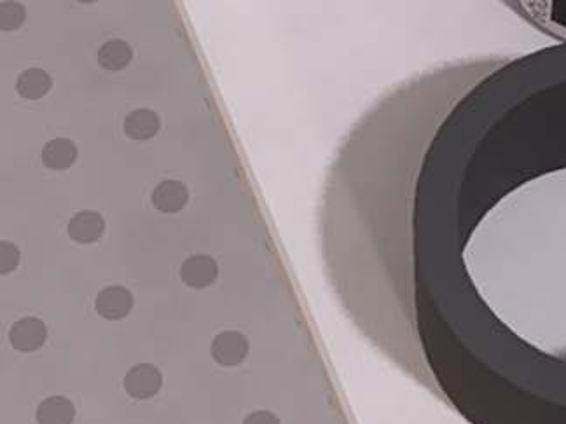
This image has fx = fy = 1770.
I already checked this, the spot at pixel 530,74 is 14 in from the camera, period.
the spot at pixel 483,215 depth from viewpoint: 15.2 in
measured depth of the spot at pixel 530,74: 14 in
